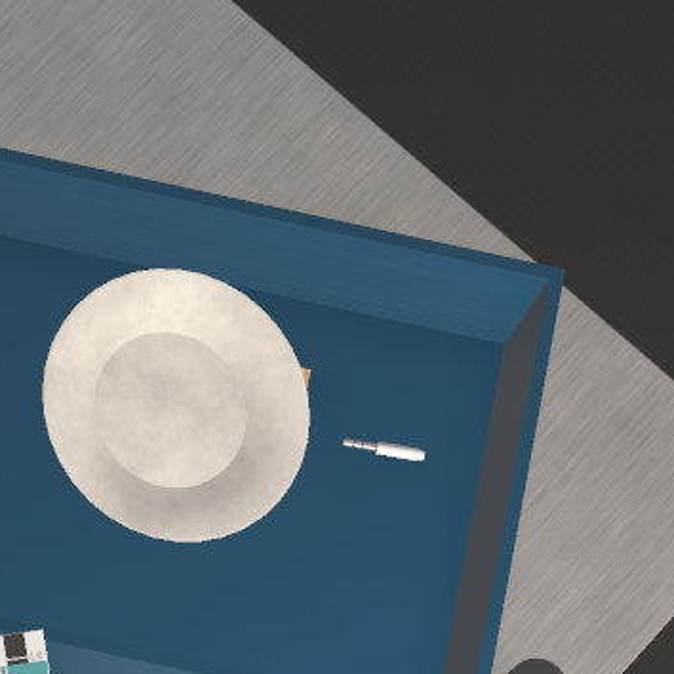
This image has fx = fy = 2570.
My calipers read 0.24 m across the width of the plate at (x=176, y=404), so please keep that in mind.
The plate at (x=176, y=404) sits 2.22 m from the camera.
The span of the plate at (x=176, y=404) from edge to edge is 0.24 m.
